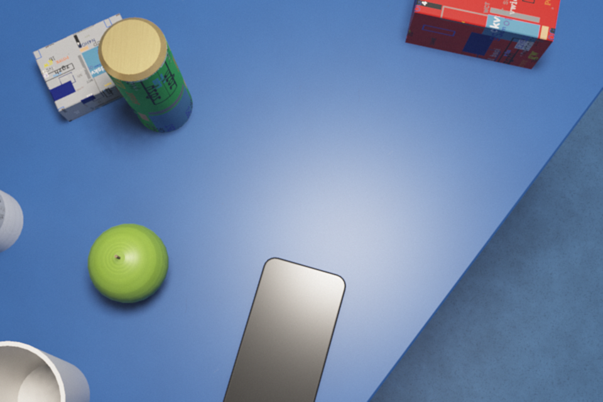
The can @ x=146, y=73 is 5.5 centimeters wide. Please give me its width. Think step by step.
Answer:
True span = 5.5 cm (given)
No estimate is needed, so the answer is 5.5 cm.
